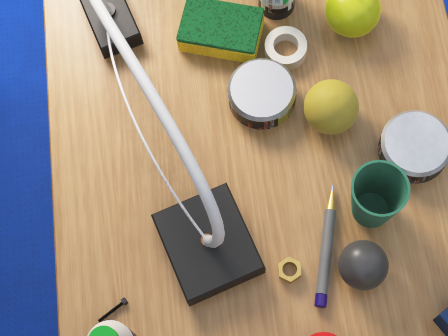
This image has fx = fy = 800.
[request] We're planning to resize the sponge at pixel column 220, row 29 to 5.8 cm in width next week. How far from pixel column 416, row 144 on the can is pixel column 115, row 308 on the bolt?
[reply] About 39.9 cm apart.
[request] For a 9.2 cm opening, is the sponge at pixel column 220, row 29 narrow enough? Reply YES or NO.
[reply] YES.
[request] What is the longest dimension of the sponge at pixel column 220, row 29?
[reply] I'd say 10.3 cm.
